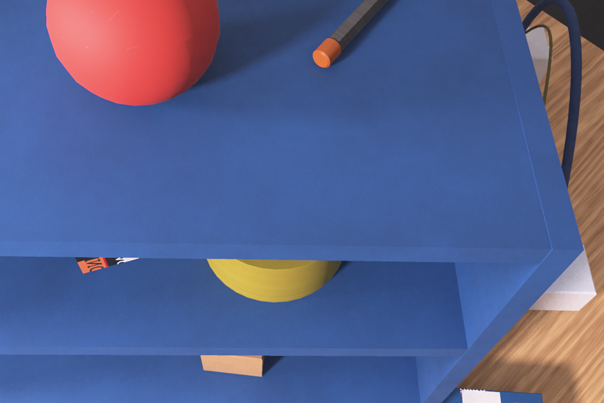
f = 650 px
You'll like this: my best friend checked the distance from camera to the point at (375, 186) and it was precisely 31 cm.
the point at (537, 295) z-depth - 34.2 cm
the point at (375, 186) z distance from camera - 31 cm
